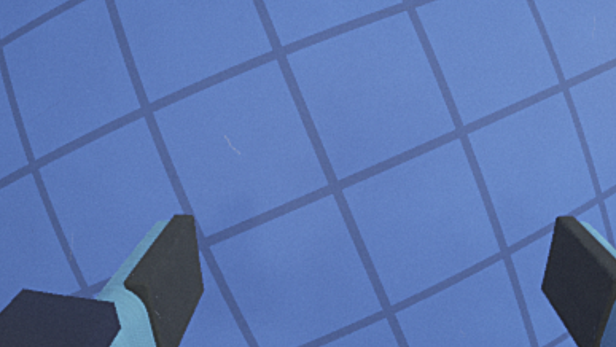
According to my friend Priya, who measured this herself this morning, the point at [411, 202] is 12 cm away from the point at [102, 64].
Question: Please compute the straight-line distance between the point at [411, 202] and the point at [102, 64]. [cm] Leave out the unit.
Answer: 12

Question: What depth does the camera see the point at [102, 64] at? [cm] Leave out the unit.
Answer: 15.1

